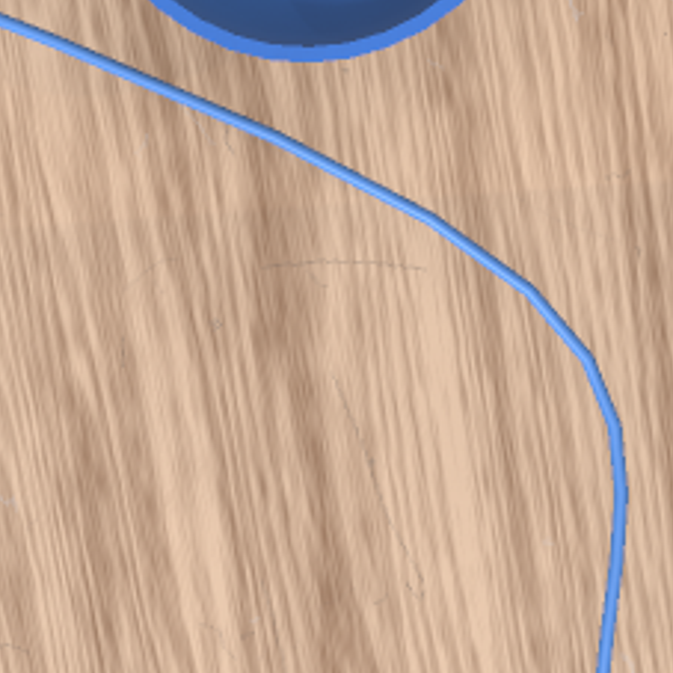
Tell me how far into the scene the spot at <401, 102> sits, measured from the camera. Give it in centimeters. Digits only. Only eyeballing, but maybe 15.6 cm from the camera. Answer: 24.6
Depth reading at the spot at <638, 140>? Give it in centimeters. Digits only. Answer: 24.6
